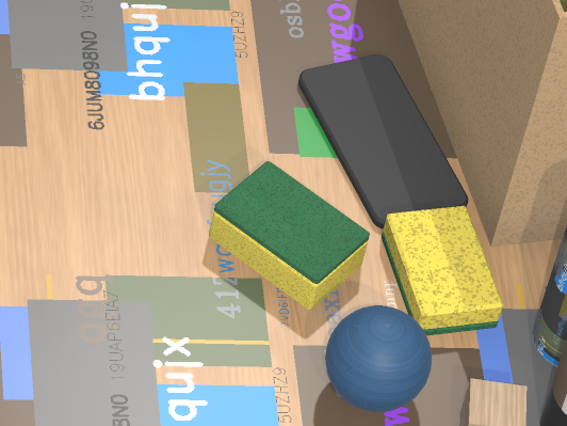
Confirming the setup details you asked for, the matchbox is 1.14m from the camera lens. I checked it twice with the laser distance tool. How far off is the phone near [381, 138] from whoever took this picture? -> 2.46m
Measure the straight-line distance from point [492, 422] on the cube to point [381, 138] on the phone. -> 0.26m
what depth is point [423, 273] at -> 2.37m
